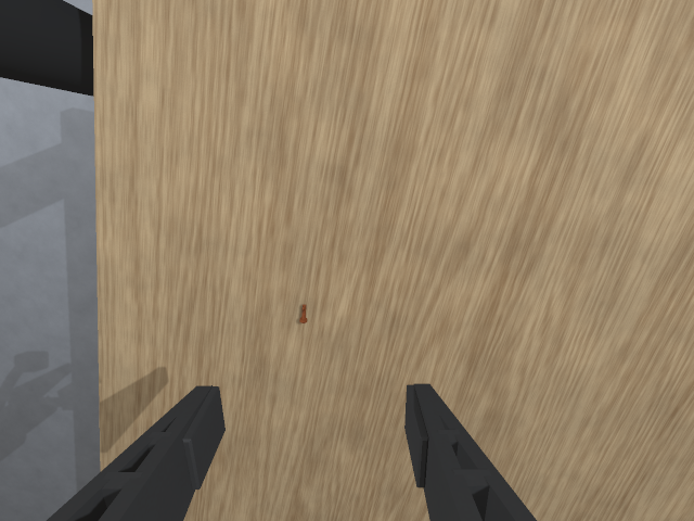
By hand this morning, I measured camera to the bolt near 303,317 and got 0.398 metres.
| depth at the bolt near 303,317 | 0.398 metres |
